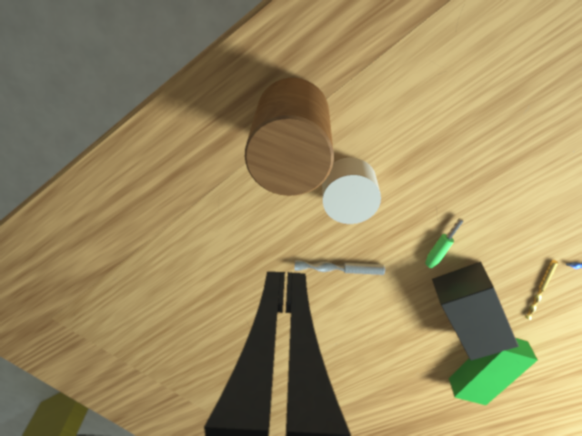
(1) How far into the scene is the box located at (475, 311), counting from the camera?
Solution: 0.312 m
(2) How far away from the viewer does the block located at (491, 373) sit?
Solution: 0.368 m
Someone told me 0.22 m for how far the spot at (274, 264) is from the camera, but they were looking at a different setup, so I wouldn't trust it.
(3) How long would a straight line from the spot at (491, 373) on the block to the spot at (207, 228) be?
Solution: 0.279 m
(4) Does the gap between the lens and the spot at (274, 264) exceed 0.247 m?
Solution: yes
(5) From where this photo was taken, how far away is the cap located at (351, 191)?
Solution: 0.261 m
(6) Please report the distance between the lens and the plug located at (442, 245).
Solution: 0.303 m
